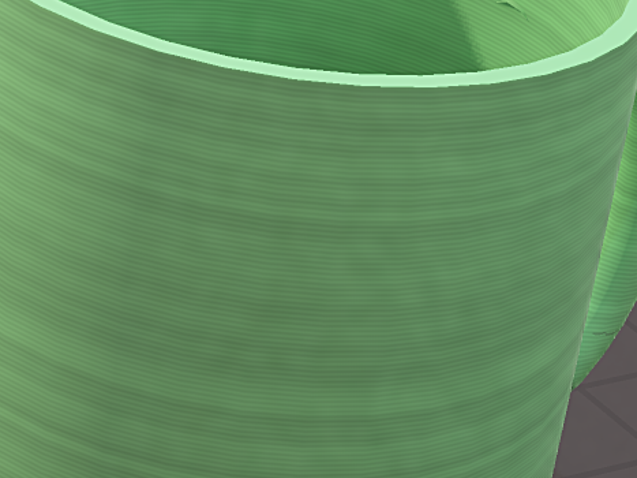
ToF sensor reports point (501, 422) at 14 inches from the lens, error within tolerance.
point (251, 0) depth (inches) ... 16.1
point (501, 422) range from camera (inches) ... 14
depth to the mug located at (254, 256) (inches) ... 13
